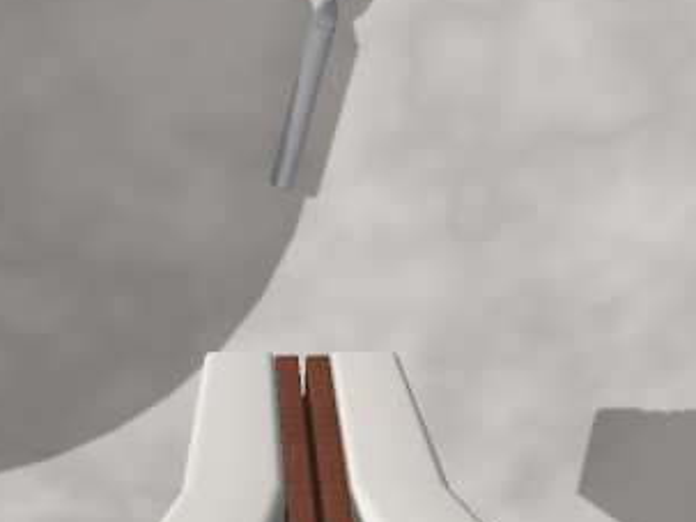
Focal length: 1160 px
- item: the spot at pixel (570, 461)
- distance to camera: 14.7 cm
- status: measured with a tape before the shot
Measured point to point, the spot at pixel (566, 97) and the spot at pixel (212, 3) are 3.7 cm apart.
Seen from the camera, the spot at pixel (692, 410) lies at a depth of 14.5 cm.
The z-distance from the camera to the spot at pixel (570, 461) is 14.7 cm.
